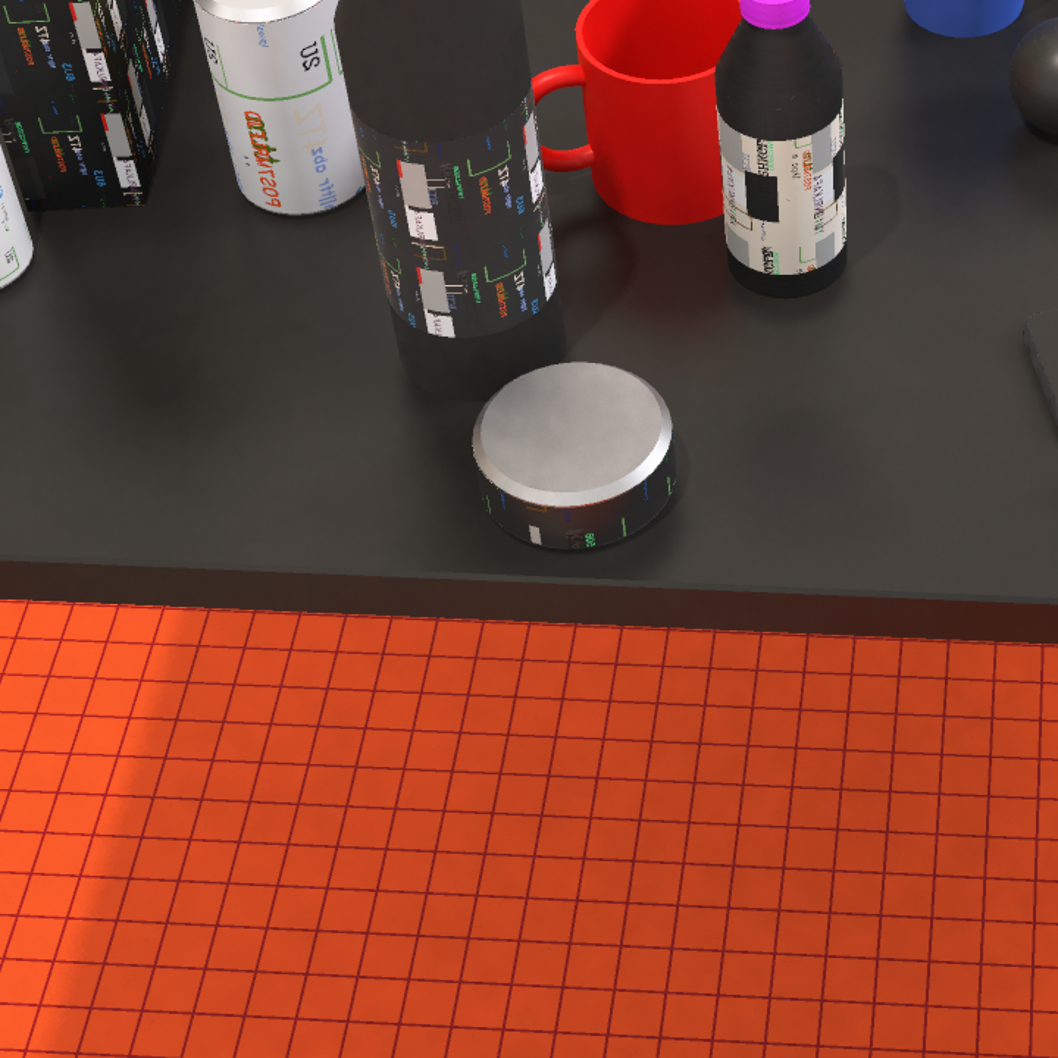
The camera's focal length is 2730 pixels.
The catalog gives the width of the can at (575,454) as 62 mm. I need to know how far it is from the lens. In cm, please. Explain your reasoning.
Real size ≈ 6.2 cm (given)
Edge pixels: (476, 469), (674, 441)
Apparent size = √((674 - 476)² + (469 - 441)²) = 200 px
Distance from the camera = focal length × real size / apparent size = 2730 × 6.2 / 200 = 84.6 cm
